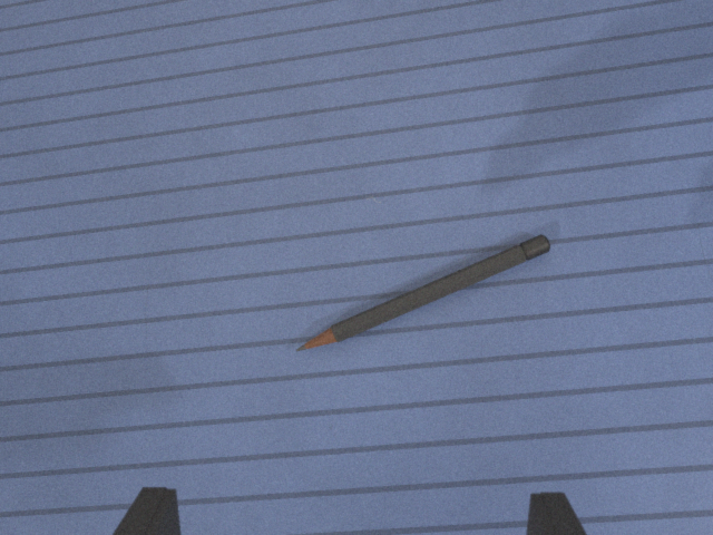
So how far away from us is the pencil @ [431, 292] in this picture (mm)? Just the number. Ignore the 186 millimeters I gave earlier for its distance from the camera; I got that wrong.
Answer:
232
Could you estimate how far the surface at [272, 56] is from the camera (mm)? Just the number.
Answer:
282
